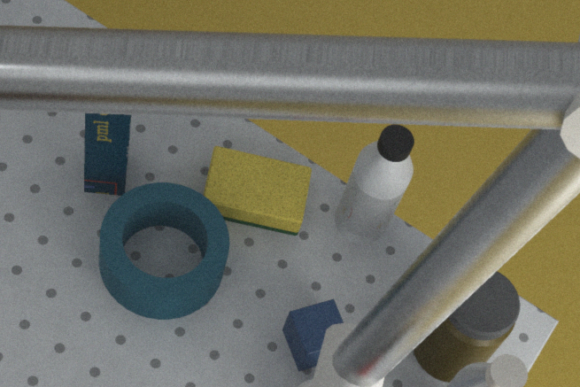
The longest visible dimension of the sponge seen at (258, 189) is 3.7 in.
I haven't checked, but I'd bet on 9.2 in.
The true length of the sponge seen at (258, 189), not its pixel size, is 3.7 in.
